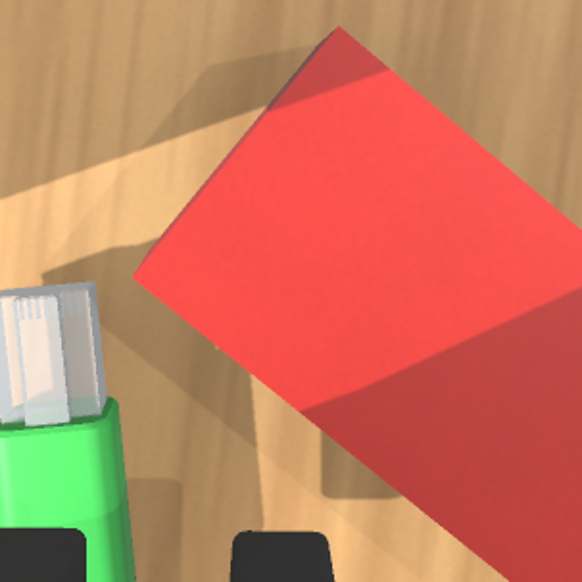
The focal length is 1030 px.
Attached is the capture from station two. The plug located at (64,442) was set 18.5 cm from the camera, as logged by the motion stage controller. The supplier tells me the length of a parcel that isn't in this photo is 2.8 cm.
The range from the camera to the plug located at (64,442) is 18.5 cm.
